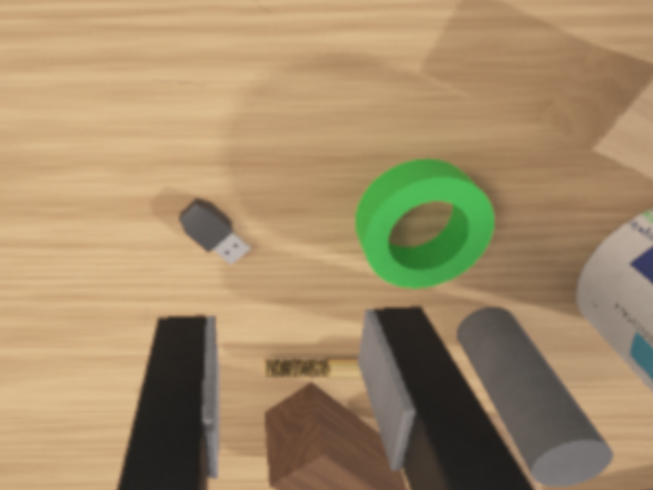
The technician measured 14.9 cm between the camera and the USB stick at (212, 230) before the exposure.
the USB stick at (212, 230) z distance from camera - 14.9 cm
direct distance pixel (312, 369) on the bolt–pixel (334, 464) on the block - 3.4 cm
